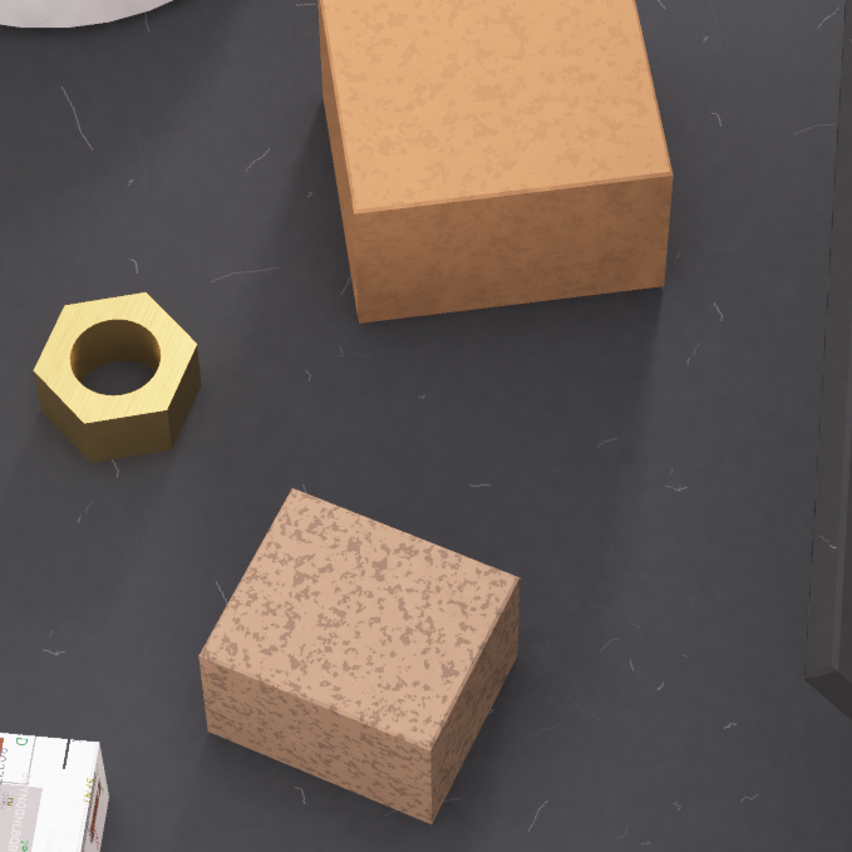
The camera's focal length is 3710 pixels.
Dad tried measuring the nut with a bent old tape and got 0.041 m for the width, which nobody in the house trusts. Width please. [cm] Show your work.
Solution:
Distance from the camera ≈ 99.2 cm
Opposite edges: (38, 390), (199, 364)
Size in the image = √((199 − 38)² + (390 − 364)²) = 163 px
Actual size = distance from the camera × size in the image / focal length = 99.2 × 163 / 3710 = 4.4 cm
